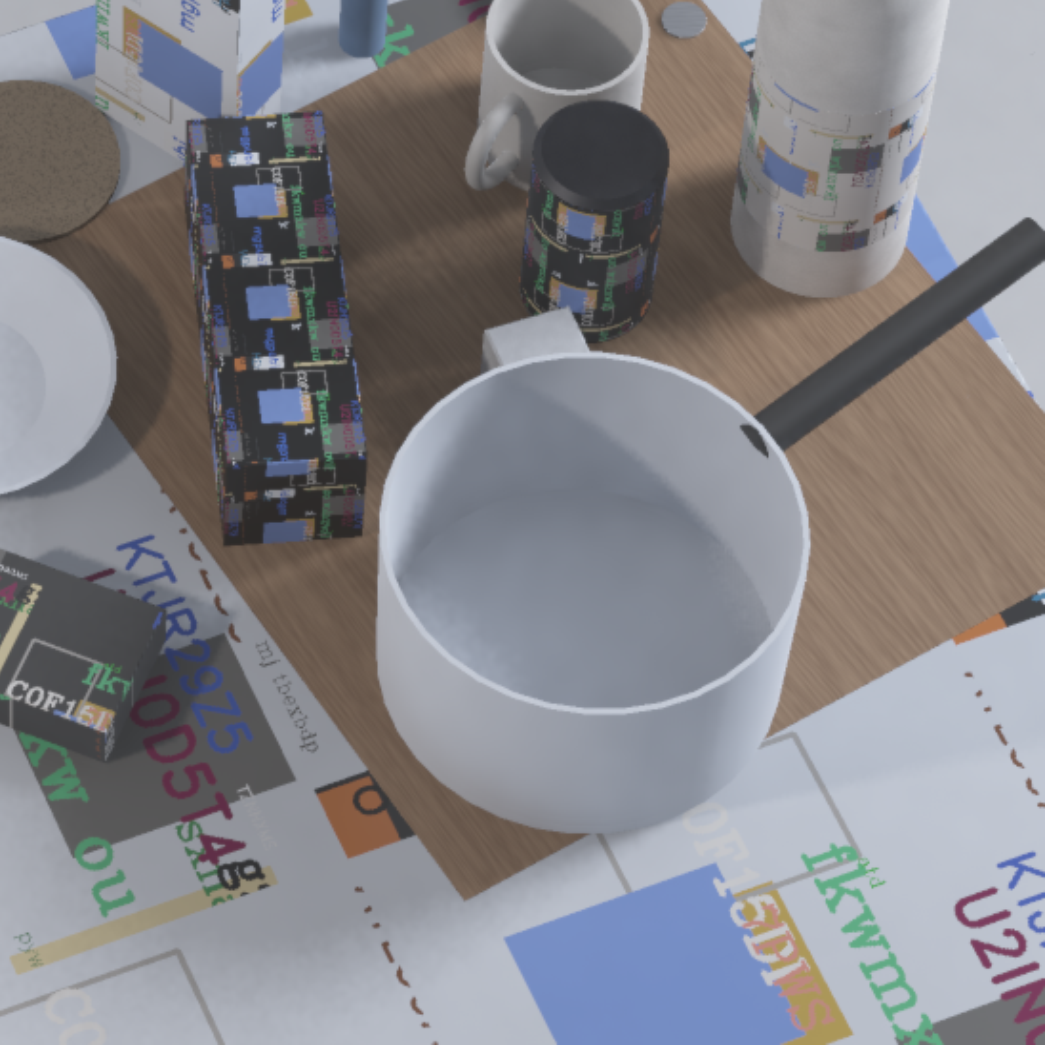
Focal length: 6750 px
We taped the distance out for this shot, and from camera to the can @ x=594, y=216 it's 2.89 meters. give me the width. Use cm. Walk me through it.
Depth: about 289.0 cm (from the question)
Edge pixels: (527, 213), (660, 228)
Apparent size = sqrt((660 - 527)^2 + (228 - 213)^2) = 134 px
True size = depth * apparent size / focal length = 289.0 * 134 / 6750 = 5.7 cm
